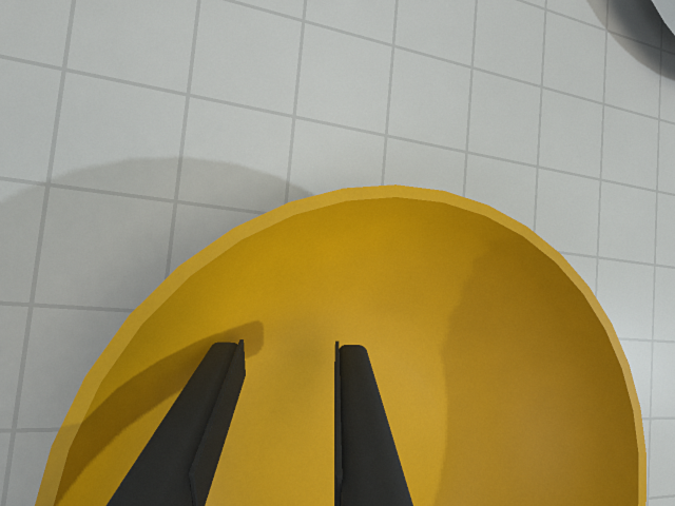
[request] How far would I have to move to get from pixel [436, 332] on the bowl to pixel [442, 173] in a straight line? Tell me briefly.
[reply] 6 cm
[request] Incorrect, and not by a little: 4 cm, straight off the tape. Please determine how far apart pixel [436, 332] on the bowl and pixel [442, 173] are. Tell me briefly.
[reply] Straight line: 4 cm.
